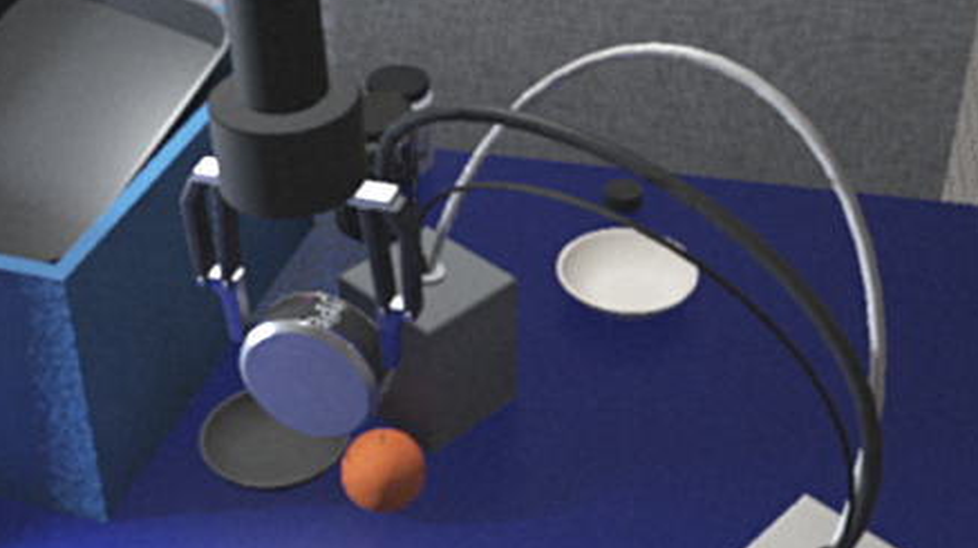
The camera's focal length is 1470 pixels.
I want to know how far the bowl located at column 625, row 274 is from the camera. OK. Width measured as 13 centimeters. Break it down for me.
True span = 13.0 cm (from the question)
Opposite edges: (567, 247), (679, 303)
Span in pixels = √((679 - 567)² + (303 - 247)²) = 125 px
Distance = focal length · true span / span in pixels = 1470 · 13.0 / 125 = 152.9 cm
